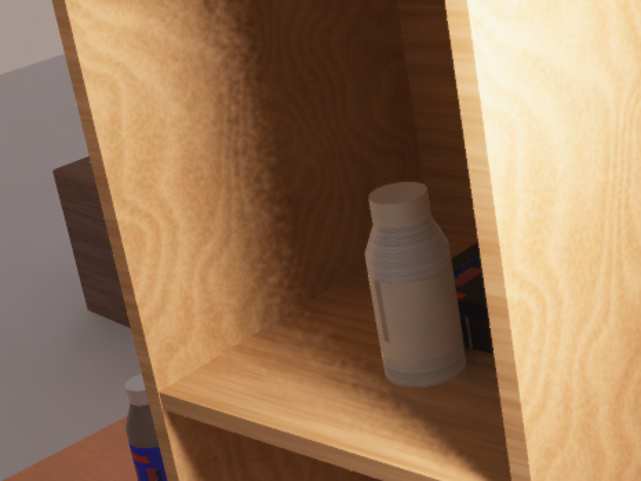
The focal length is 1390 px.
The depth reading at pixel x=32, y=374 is 3.034 m.
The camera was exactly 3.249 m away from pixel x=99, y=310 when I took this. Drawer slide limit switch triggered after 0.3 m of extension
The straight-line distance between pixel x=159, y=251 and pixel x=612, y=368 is 0.255 m.
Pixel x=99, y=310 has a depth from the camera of 3.249 m.
